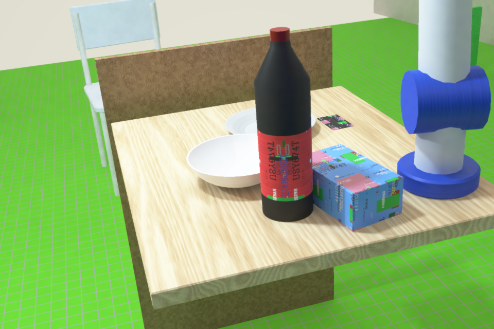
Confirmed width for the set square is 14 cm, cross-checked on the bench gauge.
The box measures 15.7 cm across.
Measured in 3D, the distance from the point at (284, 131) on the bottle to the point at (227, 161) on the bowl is 30.2 cm.
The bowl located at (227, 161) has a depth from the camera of 118 cm.
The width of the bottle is 8.5 cm.
